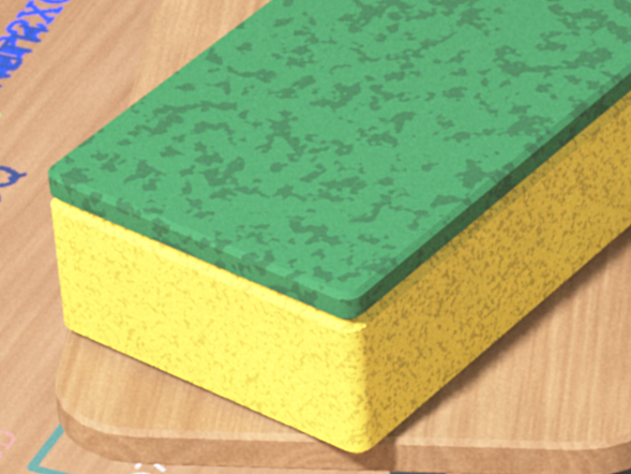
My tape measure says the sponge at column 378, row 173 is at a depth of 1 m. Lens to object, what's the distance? 1 m
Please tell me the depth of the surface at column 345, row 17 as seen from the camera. 1.046 m
